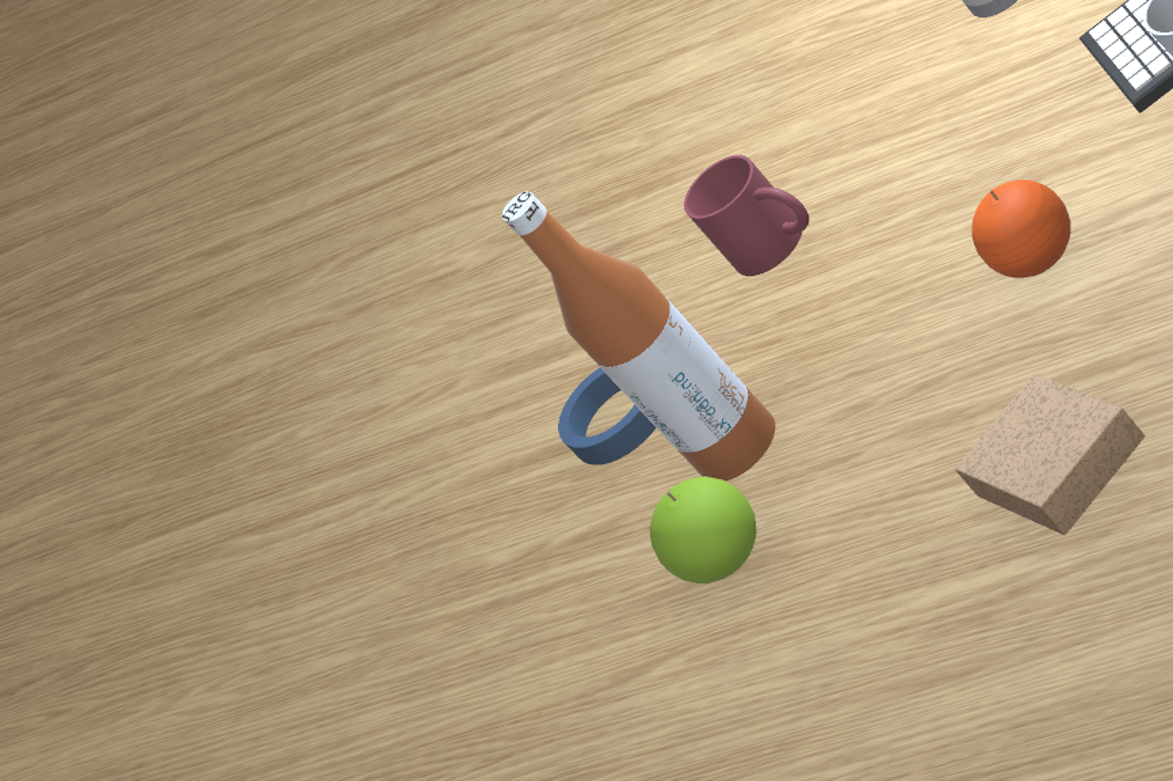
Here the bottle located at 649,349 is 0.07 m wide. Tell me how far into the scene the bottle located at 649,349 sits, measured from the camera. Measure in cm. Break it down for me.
True span = 7.0 cm (given)
Edge pixels: (598, 363), (667, 300)
Span in pixels = √((667 - 598)² + (363 - 300)²) = 93 px
Focal length ≈ 3660 px
Distance = focal length · true span / span in pixels = 3660 · 7.0 / 93 = 275.5 cm
